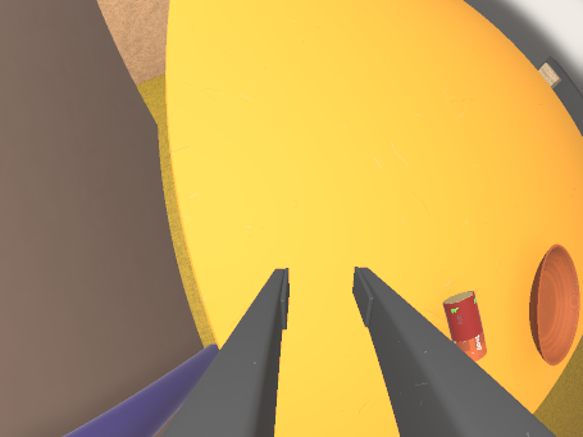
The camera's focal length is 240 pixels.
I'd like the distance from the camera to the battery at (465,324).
124 millimeters.
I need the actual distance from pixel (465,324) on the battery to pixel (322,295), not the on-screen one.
104 millimeters.
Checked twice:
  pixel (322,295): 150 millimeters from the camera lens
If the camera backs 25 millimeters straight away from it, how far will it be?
175 millimeters.
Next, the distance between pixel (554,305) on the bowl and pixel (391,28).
446 millimeters.
